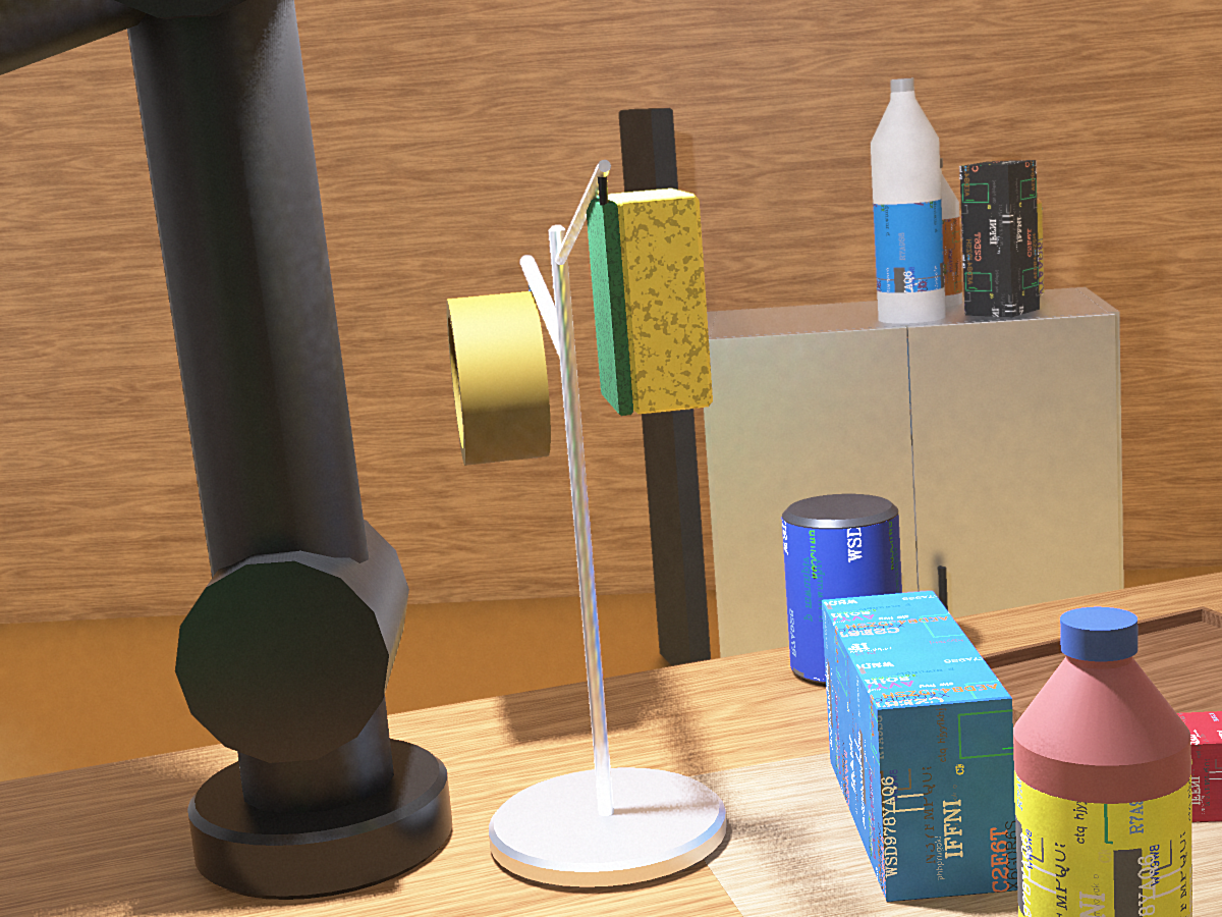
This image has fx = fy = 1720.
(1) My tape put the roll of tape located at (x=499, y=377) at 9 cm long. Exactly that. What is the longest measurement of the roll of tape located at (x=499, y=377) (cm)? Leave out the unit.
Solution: 9
